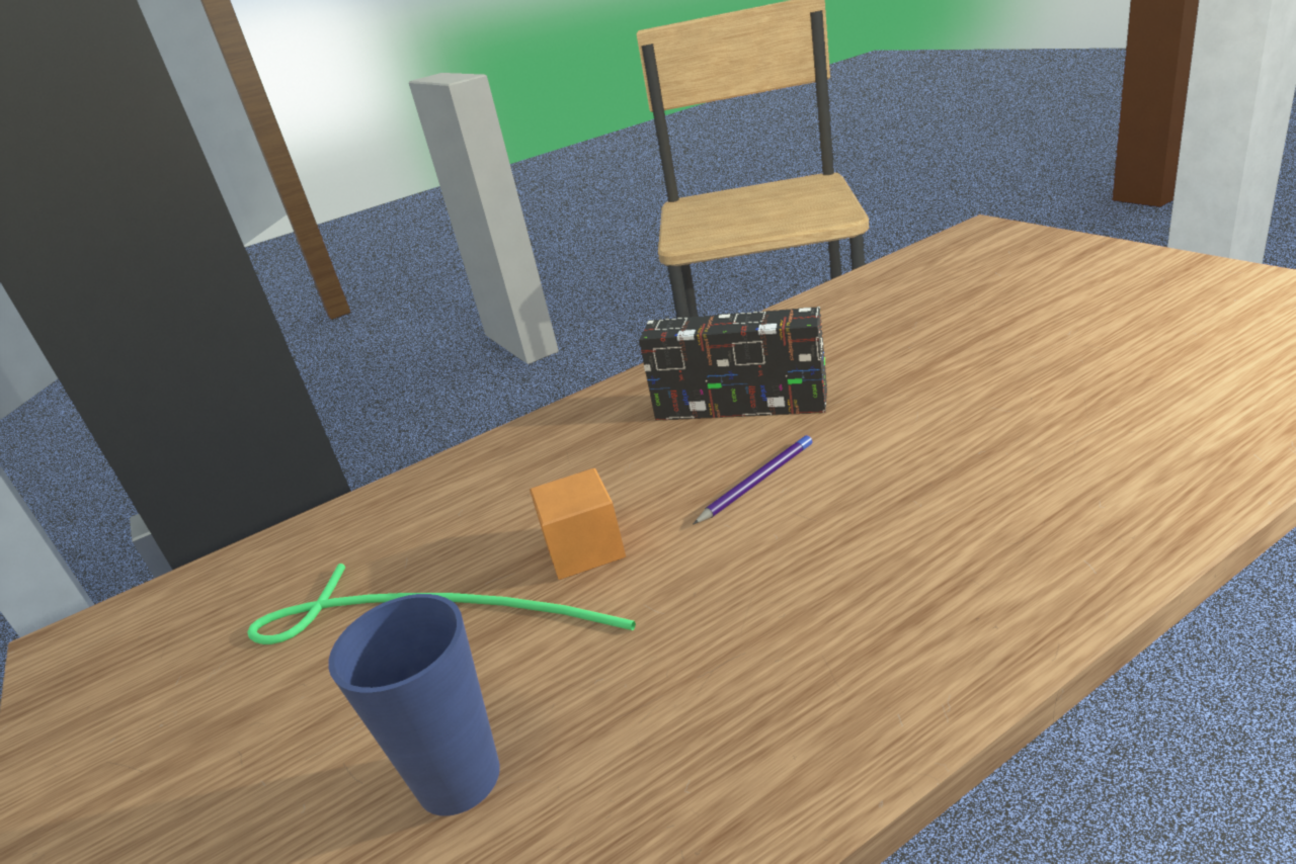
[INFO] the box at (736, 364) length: 16.2 centimetres
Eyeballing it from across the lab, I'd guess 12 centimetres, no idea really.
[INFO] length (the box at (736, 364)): 16.2 centimetres
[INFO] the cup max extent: 12.2 centimetres
